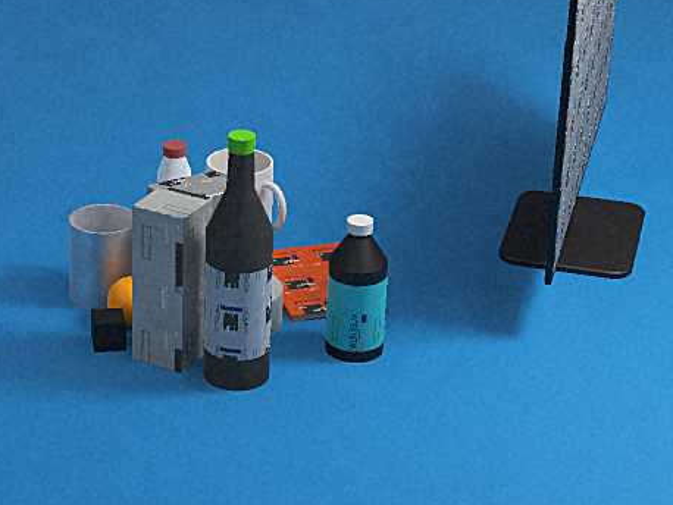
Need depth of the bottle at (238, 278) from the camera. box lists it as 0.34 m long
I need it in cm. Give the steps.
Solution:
Real size = 34.0 cm (as stated)
Endpoints: (235, 390), (243, 130)
Apparent size = sqrt((243 - 235)^2 + (390 - 130)^2) = 260 px
Focal length: about 2100 px
Depth = focal length * real size / apparent size = 2100 * 34.0 / 260 = 274.6 cm
